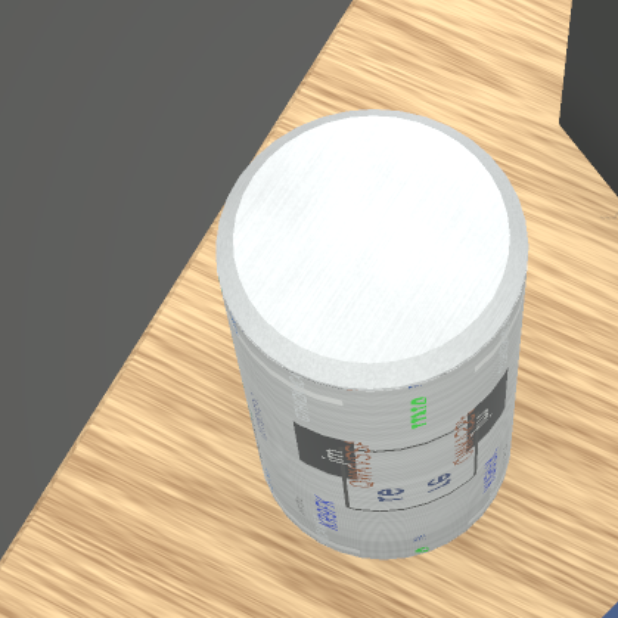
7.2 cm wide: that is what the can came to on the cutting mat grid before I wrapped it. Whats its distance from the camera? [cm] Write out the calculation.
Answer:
Physical span: about 7.2 cm (your figure)
Edges: (239, 365), (523, 301)
Span in pixels = sqrt((523 - 239)^2 + (365 - 301)^2) = 291 px
Focal length: about 1990 px
Depth = focal length * physical span / span in pixels = 1990 * 7.2 / 291 = 49.2 cm
